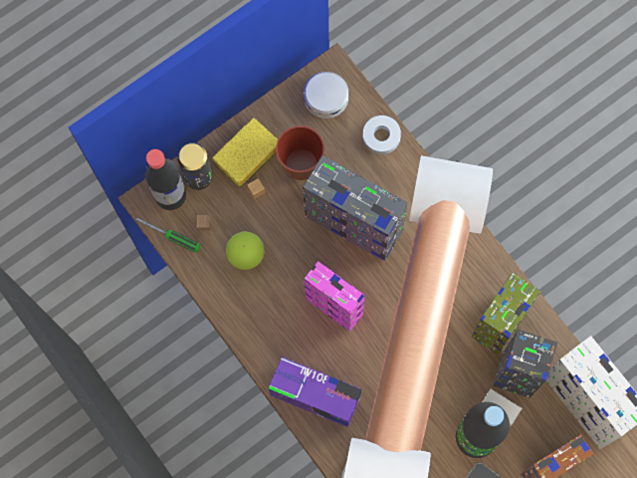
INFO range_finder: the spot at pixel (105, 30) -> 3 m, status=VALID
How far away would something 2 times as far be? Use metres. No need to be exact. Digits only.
6
